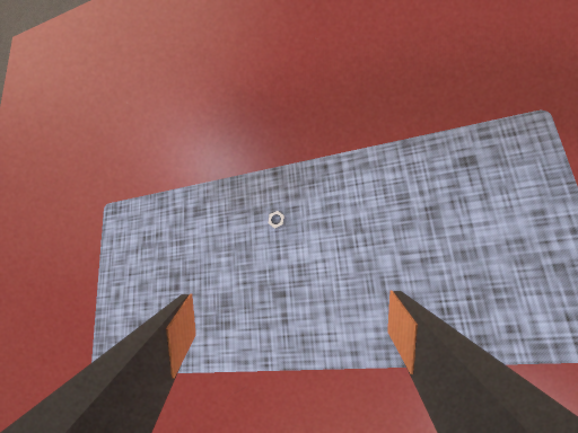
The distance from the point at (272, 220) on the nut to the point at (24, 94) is 61.9 cm.
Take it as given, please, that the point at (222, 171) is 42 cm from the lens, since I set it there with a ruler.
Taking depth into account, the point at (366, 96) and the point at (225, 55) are 23.6 cm apart.
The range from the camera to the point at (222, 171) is 42 cm.
